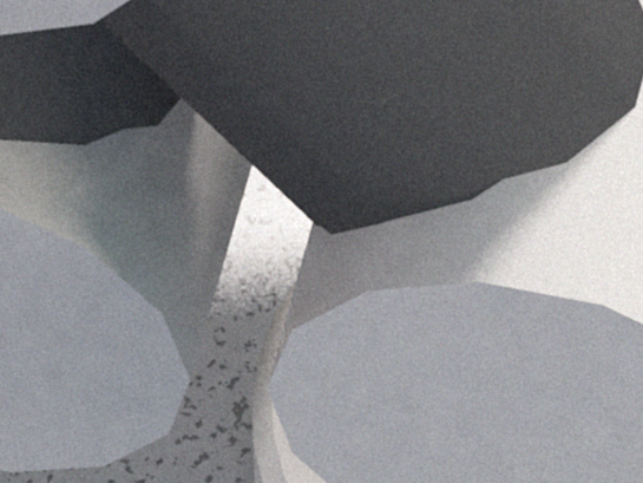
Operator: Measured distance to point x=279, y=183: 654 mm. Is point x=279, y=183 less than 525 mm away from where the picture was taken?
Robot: no
